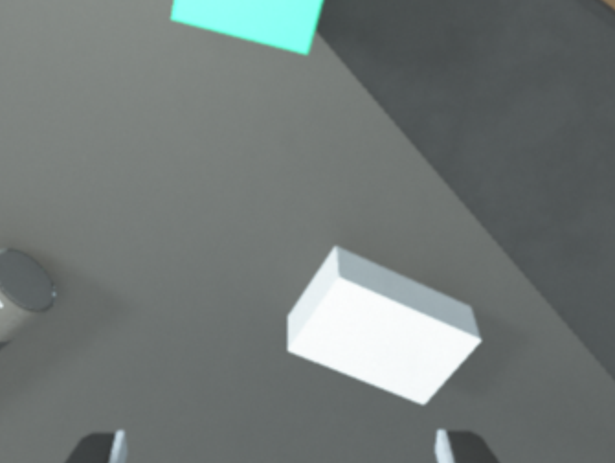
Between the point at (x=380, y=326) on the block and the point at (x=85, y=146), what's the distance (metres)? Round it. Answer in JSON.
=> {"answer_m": 0.08}
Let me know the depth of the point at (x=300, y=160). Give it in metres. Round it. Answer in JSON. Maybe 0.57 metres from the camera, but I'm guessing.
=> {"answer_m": 0.18}
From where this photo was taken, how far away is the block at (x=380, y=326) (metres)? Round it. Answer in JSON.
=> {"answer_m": 0.19}
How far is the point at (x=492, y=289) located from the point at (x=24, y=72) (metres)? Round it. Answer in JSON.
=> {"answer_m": 0.12}
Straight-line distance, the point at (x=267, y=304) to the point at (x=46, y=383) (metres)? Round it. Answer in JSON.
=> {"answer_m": 0.07}
